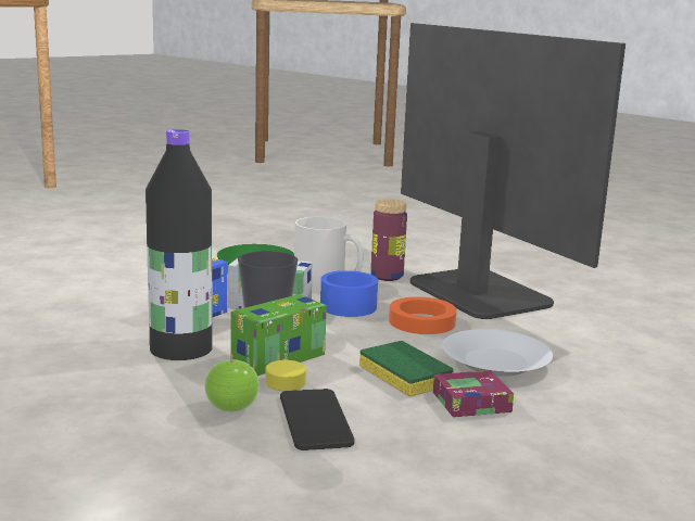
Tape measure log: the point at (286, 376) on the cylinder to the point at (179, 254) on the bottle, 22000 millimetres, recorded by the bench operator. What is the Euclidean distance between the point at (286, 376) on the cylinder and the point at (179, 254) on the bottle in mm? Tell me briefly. 22000 millimetres can't be right. It looks like about 218 millimetres.
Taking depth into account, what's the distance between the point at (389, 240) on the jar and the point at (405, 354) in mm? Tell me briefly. ~392 millimetres
